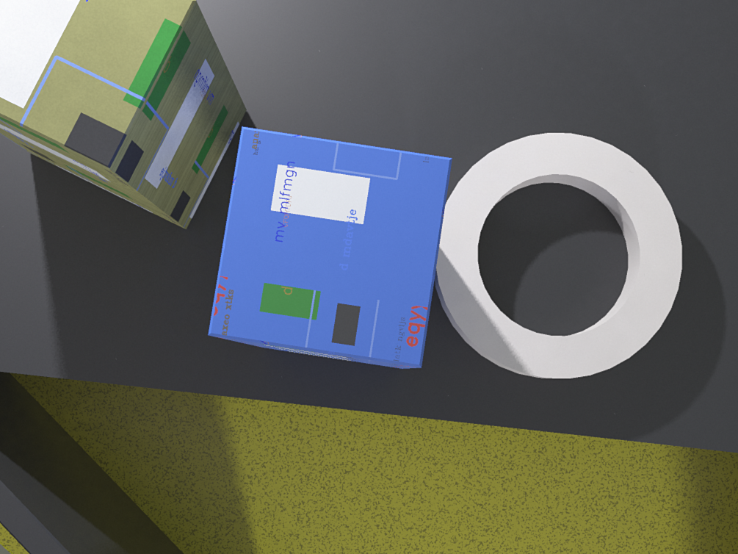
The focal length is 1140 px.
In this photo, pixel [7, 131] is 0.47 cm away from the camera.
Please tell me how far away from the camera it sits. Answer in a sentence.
0.47 cm can't be right. It looks like about 0.47 m.
